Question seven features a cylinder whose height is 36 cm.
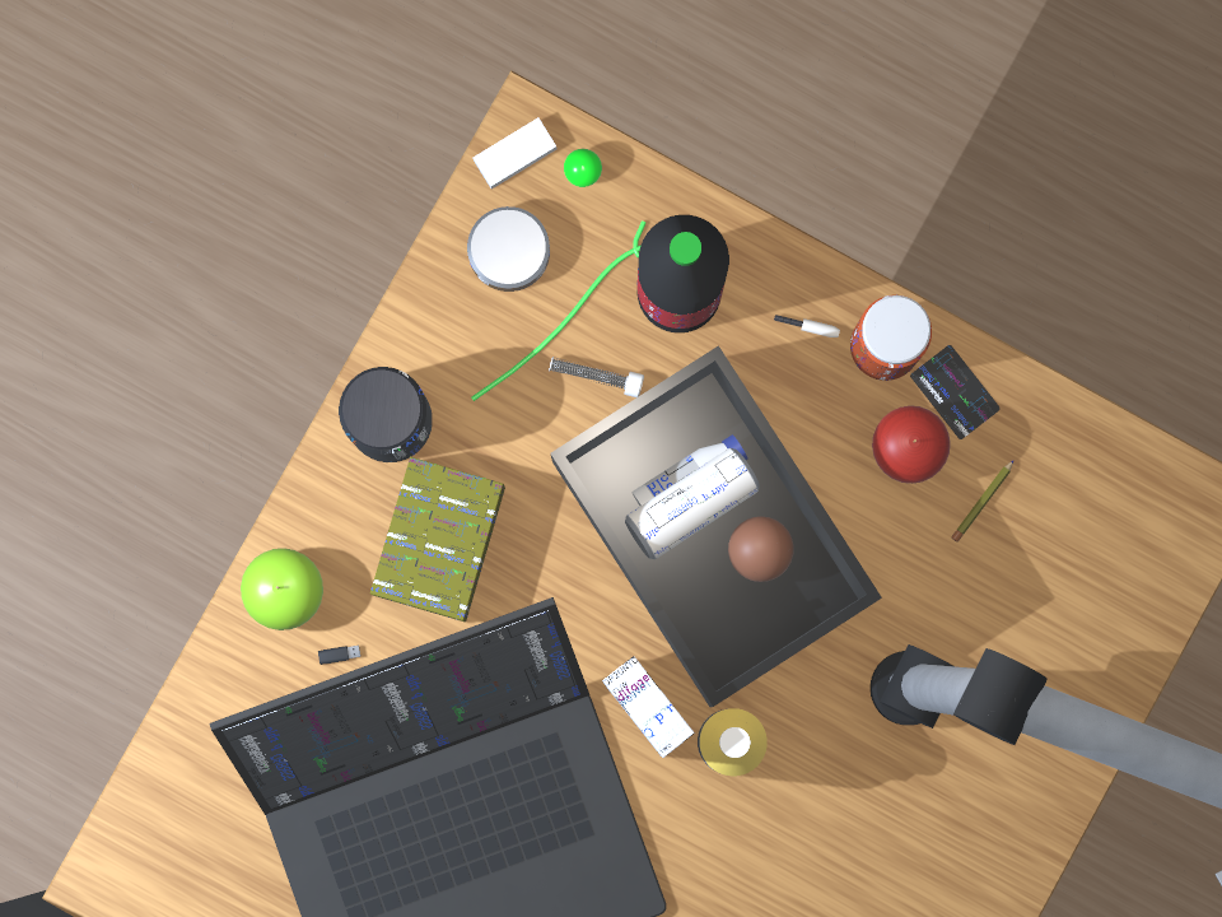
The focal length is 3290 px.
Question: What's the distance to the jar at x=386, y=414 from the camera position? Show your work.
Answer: True size ~ 8.5 cm
Endpoints: (354, 442), (418, 385)
Size in pixels = sqrt((418 - 354)**2 + (442 - 385)**2) = 86 px
Distance from the camera = focal length * true size / size in pixels = 3290 * 8.5 / 86 = 325.2 cm
